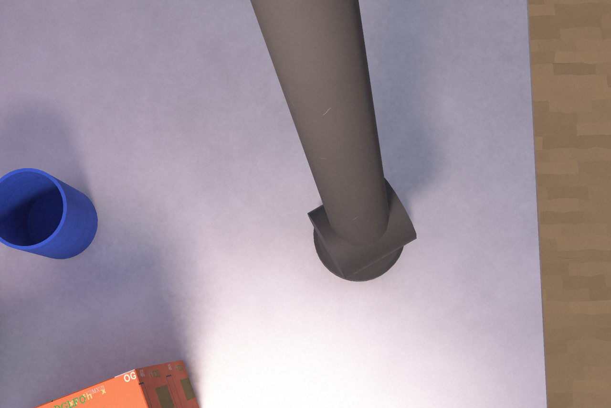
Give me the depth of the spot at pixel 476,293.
About 86.2 centimeters
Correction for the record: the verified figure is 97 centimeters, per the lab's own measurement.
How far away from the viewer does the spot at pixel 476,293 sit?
97 centimeters
